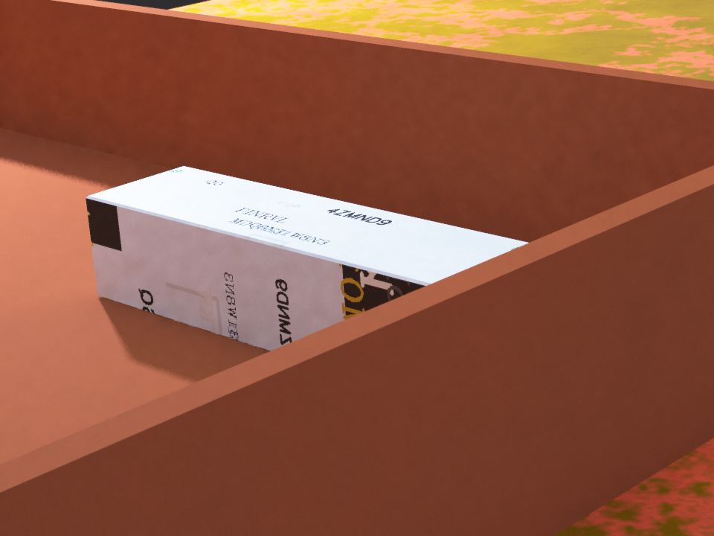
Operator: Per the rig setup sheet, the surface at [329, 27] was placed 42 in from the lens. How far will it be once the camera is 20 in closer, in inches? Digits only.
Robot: 22
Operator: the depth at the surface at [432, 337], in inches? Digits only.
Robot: 14.2
